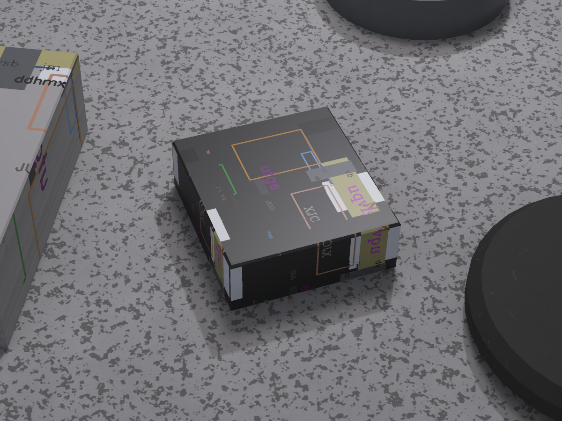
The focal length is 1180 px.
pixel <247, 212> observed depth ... 47.7cm
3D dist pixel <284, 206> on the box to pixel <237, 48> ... 14.7cm
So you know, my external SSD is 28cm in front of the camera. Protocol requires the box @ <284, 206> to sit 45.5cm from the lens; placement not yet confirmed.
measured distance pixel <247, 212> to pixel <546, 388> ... 13.6cm
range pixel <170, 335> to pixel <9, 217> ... 7.8cm
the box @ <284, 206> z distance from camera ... 48cm
